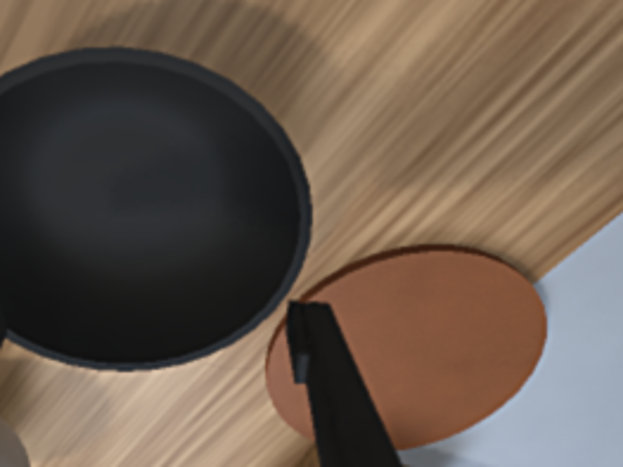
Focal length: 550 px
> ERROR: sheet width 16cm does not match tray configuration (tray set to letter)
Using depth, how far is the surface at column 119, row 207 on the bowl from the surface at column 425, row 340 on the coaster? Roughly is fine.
11cm.
